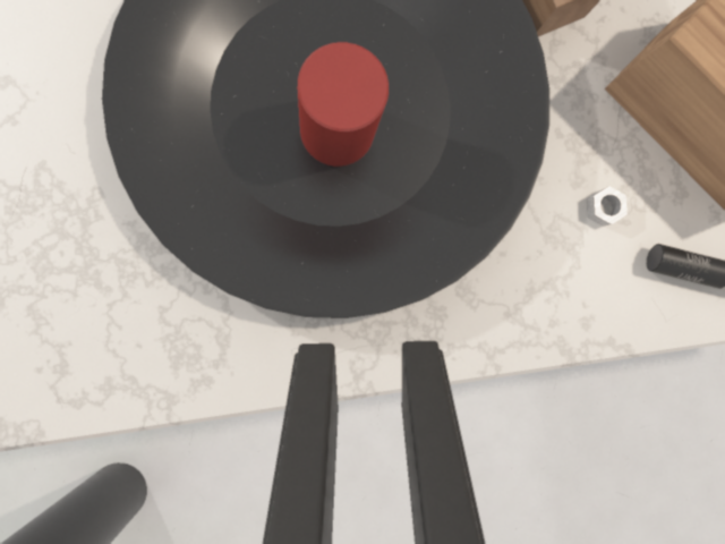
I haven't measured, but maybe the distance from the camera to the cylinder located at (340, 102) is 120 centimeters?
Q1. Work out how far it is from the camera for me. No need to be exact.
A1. Approximately 22 centimeters

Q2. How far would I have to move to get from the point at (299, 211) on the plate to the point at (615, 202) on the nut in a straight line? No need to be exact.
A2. Approximately 15 centimeters

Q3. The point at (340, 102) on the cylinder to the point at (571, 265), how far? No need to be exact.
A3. Approximately 14 centimeters

